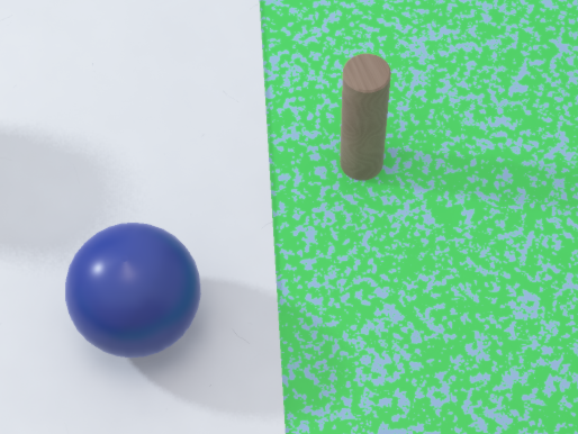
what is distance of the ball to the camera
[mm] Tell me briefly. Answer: In camera coordinates, the ball has a depth of 599 mm.
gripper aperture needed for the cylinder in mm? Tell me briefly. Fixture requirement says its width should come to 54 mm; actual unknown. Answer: In reality, the cylinder is 23 mm wide.
